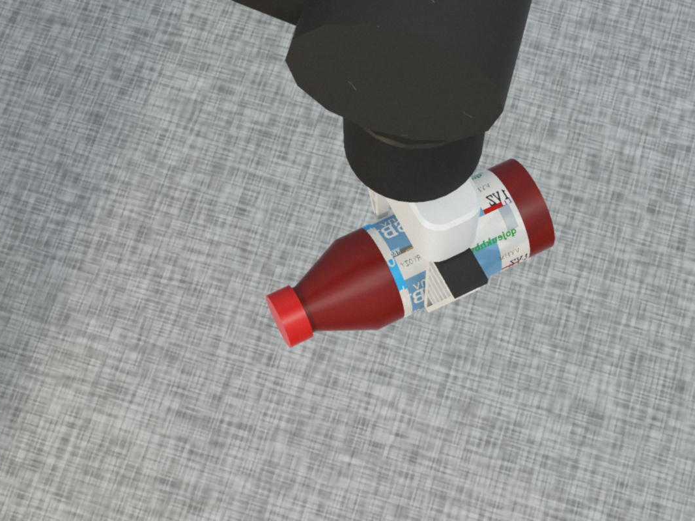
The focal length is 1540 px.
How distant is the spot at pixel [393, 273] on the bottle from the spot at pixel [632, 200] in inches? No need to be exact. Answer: 39
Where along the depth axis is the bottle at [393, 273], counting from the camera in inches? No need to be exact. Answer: 31
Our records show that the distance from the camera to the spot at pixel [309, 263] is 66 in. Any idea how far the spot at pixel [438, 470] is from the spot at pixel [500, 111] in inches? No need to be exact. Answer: 43
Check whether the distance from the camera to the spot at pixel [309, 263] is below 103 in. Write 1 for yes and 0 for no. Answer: 1
